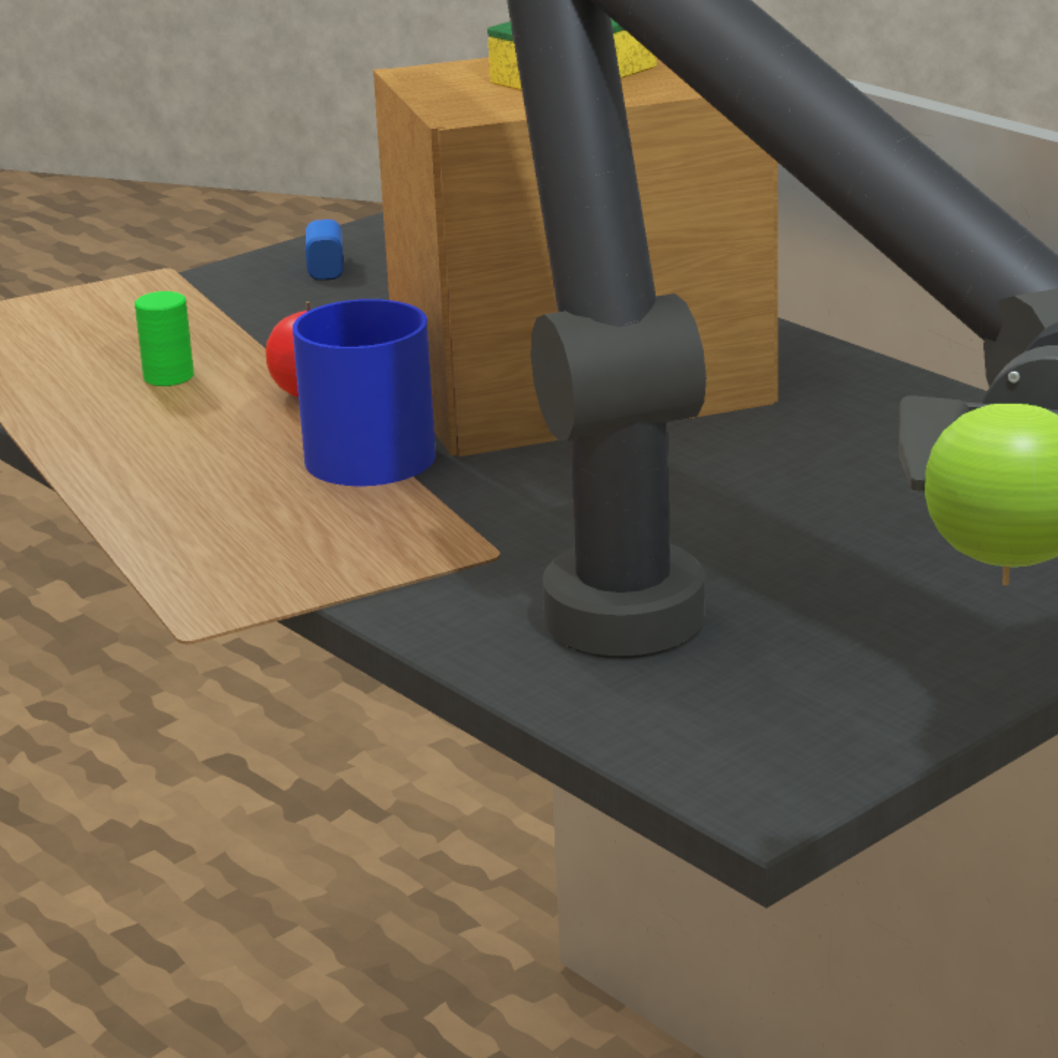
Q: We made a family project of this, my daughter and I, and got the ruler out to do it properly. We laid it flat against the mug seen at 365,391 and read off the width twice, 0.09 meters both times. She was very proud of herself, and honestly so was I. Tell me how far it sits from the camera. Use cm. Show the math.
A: Actual size ≈ 9.0 cm (as stated)
Edges: (299, 398), (431, 387)
Apparent size = sqrt((431 - 299)^2 + (398 - 387)^2) = 132 px
Focal length ≈ 2390 px
Depth = focal length * actual size / apparent size = 2390 * 9.0 / 132 = 163.0 cm
